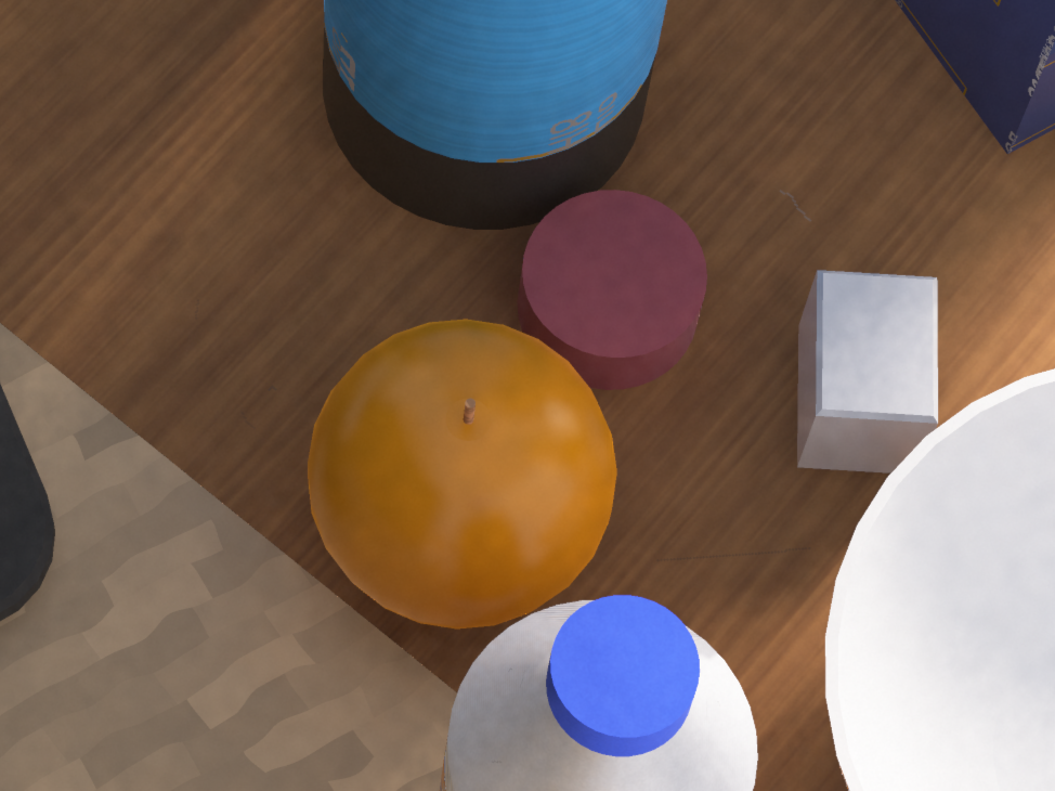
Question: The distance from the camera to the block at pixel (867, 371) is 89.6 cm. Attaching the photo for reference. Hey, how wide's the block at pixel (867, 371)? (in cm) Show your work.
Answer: Distance from the camera ≈ 89.6 cm (from the question)
Opposite edges: (799, 370), (937, 372)
Apparent size = √((937 - 799)² + (372 - 370)²) = 138 px
Focal length ≈ 3540 px
True size = distance from the camera · apparent size / focal length = 89.6 · 138 / 3540 = 3.5 cm
